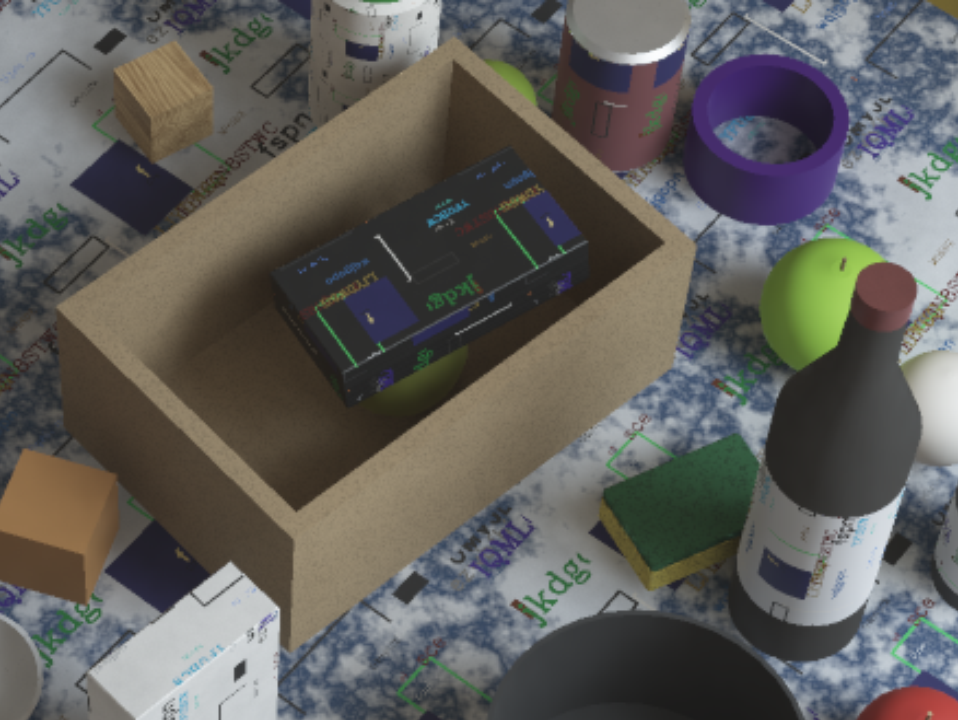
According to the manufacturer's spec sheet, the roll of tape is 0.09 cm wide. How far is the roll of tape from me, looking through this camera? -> approx. 2.04m
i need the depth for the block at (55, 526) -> approx. 1.83m
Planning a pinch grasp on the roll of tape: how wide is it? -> I think there's been a mix-up: it looks like 0.09m, not 0.09 cm.
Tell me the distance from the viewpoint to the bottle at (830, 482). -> approx. 1.69m
